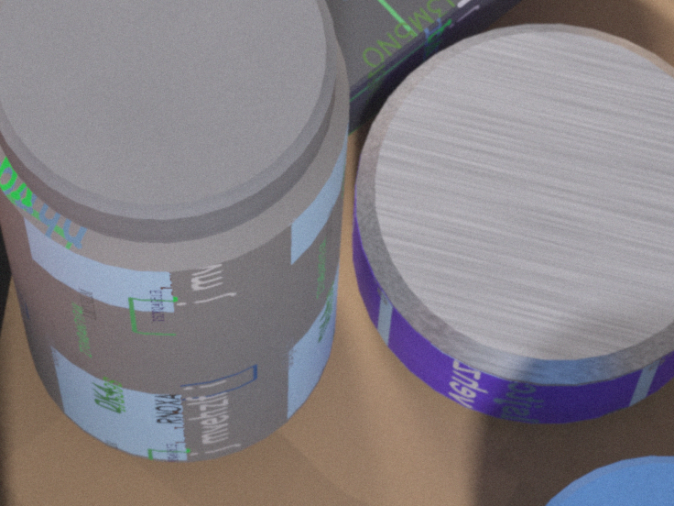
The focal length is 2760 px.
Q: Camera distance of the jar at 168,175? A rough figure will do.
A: I'd estimate 19 inches.
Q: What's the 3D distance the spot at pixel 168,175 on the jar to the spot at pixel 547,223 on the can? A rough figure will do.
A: Close to 5 inches.
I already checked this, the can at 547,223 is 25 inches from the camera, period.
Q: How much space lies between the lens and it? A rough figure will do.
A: You said it's 25 inches.
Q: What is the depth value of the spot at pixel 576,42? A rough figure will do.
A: That's 26 inches.
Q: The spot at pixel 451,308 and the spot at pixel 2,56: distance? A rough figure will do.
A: I get 6 inches.
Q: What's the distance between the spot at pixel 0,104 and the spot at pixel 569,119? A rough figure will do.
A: 7 inches
